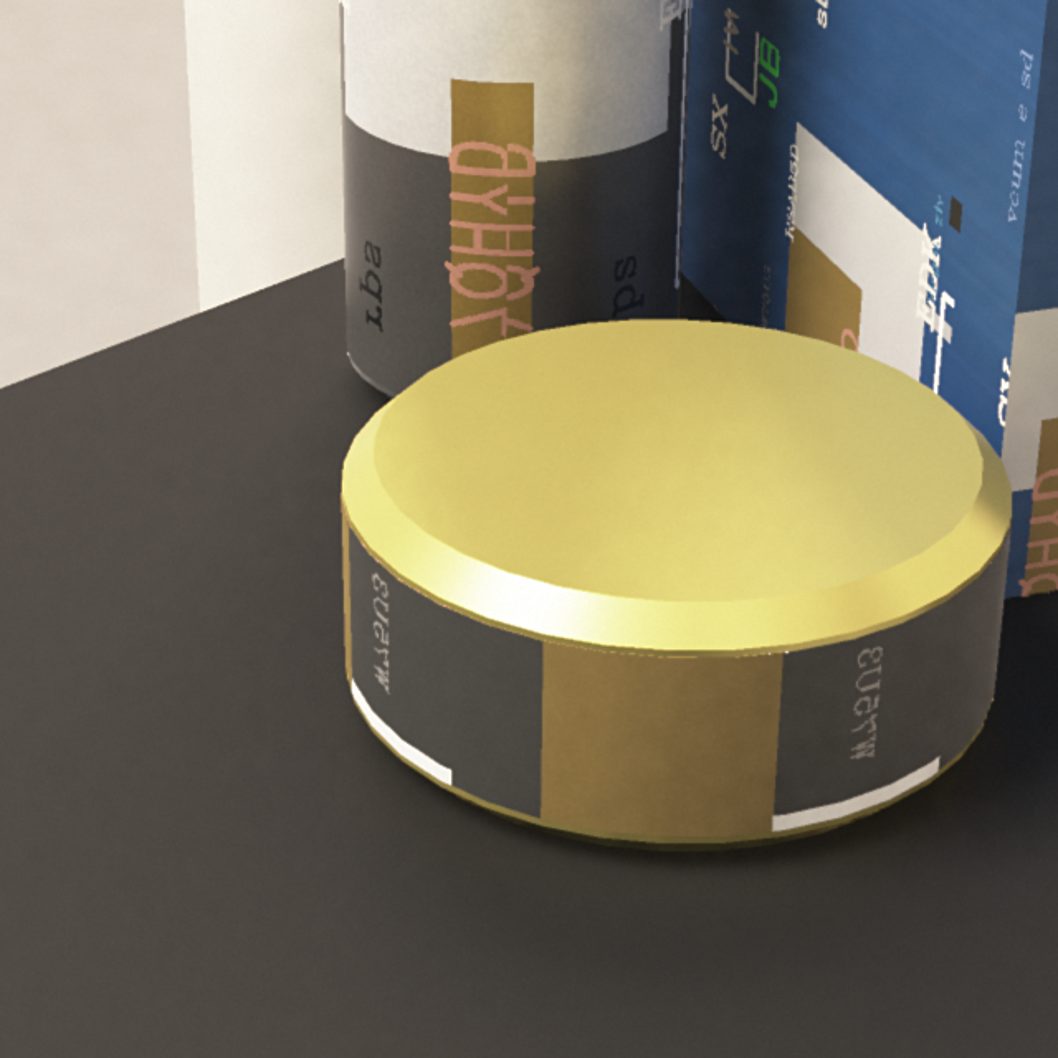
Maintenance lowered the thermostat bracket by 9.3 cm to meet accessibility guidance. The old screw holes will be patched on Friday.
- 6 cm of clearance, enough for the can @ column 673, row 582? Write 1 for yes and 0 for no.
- 0
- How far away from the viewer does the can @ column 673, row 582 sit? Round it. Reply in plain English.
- The z-distance from the camera to the can @ column 673, row 582 is 34 cm.
